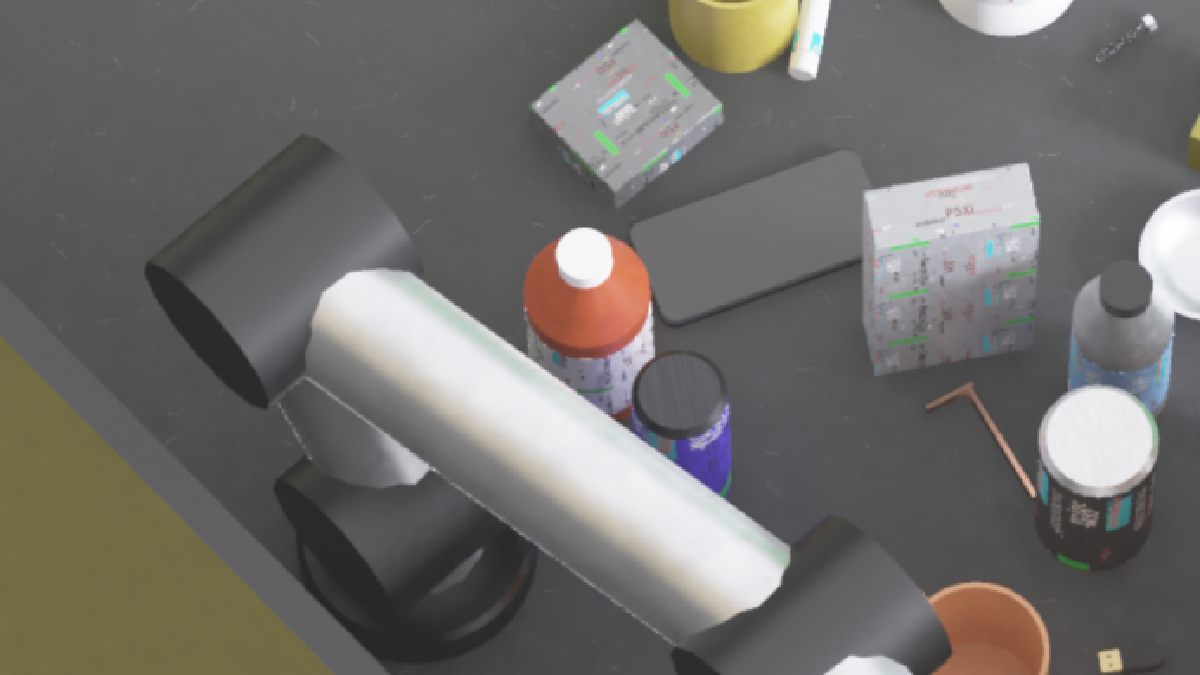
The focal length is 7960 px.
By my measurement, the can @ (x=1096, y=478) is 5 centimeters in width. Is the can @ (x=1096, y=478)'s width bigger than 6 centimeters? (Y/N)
N
